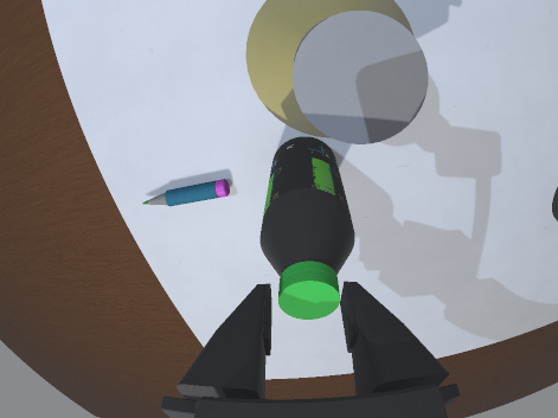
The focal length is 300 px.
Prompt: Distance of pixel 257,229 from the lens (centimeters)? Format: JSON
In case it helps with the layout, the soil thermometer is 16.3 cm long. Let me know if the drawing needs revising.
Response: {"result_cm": 30.6}

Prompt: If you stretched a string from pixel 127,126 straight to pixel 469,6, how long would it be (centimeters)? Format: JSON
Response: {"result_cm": 31.6}

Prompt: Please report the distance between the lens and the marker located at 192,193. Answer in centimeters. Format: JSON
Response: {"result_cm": 26.9}

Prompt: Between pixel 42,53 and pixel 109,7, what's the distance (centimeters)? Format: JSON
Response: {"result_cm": 120.4}

